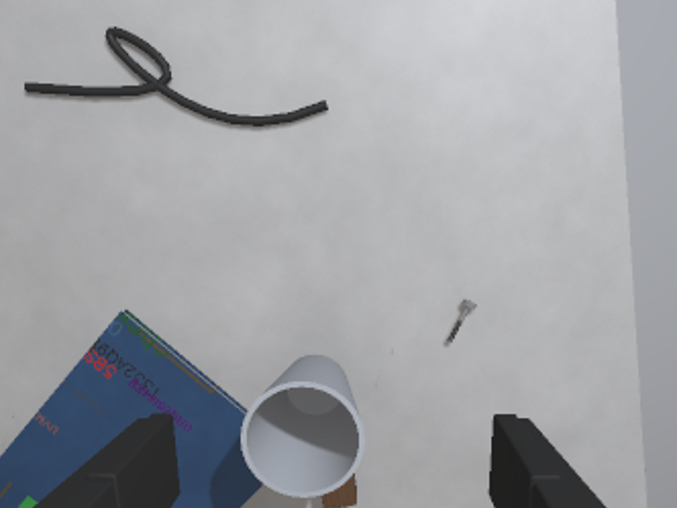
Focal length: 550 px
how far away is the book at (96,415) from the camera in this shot roughly 37.8 centimetres
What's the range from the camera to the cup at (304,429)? roughly 35.6 centimetres
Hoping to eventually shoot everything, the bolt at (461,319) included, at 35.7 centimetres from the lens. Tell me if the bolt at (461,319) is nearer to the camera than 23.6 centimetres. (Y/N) N
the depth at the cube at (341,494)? roughly 36.2 centimetres
